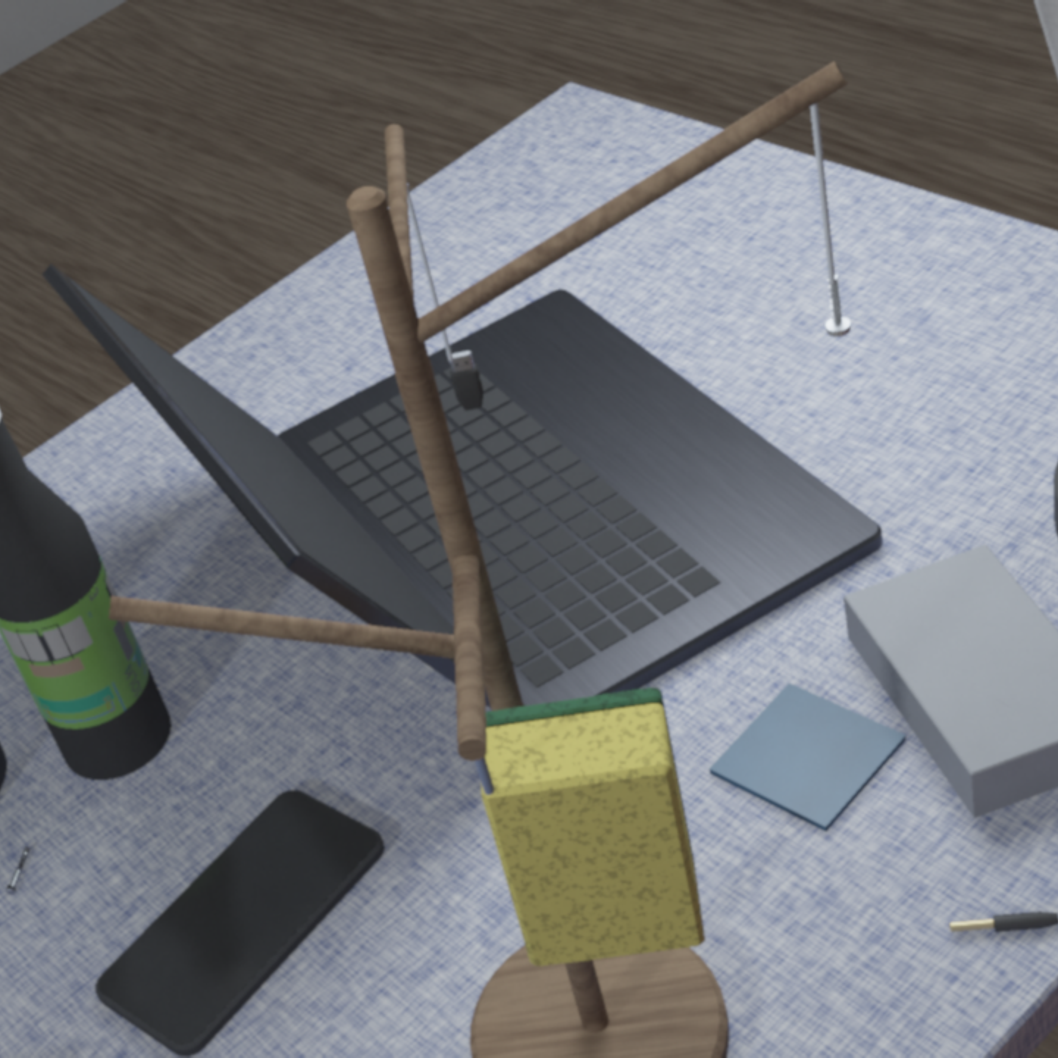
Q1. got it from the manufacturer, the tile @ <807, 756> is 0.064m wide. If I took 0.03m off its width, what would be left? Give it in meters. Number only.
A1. 0.034

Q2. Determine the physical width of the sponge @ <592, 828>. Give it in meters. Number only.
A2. 0.059

